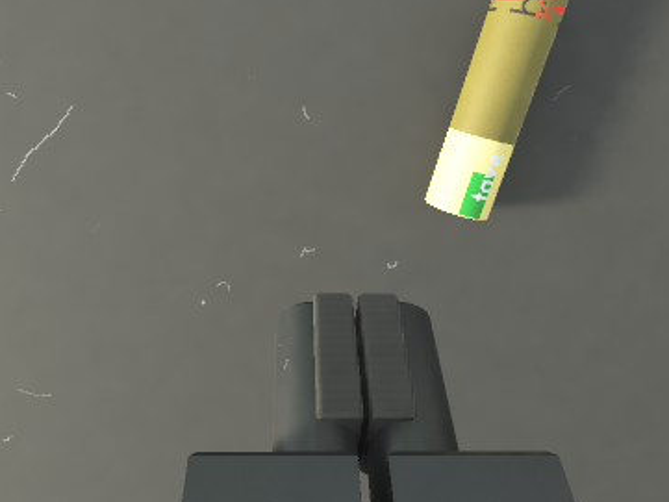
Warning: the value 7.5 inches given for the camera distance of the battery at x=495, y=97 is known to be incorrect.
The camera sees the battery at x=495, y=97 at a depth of 6.3 inches.
